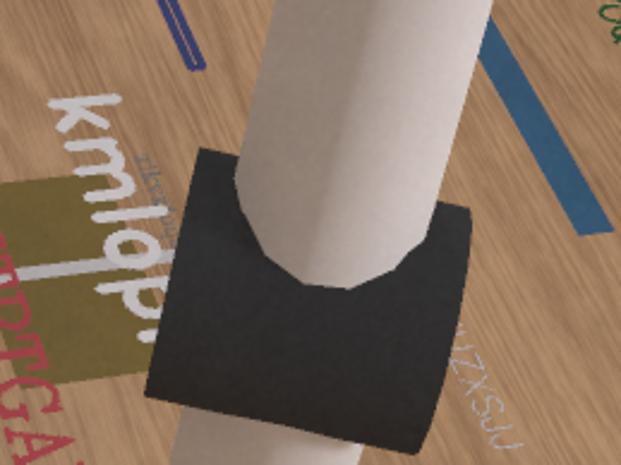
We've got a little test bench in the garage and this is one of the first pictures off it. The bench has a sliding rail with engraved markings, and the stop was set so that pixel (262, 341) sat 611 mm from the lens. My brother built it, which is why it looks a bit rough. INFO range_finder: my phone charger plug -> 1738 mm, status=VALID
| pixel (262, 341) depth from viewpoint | 611 mm |
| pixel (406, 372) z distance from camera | 613 mm |
